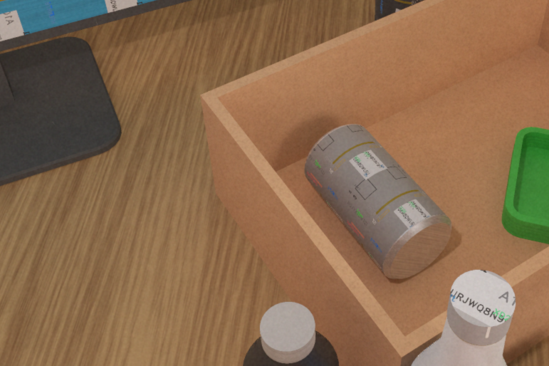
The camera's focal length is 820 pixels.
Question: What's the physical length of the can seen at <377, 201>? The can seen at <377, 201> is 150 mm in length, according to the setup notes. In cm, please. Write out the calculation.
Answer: Real size ≈ 15.0 cm (given)
No estimate is needed, so the answer is 15.0 cm.
